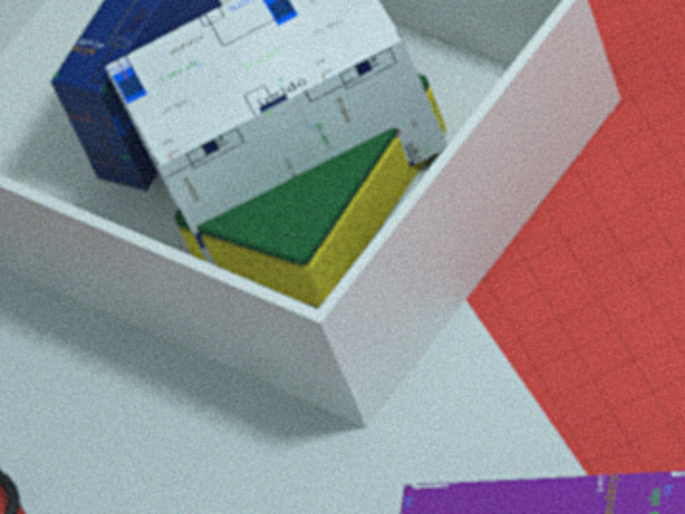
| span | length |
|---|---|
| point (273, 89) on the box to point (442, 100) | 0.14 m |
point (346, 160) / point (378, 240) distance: 0.11 m
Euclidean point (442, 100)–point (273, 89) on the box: 0.14 m
